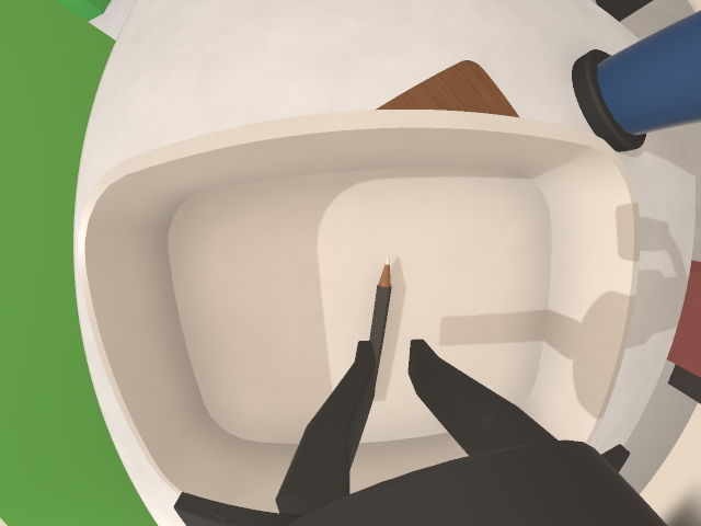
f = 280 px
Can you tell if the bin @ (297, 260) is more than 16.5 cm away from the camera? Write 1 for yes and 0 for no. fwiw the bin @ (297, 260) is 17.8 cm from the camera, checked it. 1
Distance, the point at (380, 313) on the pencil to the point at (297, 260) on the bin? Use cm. 6.3 cm
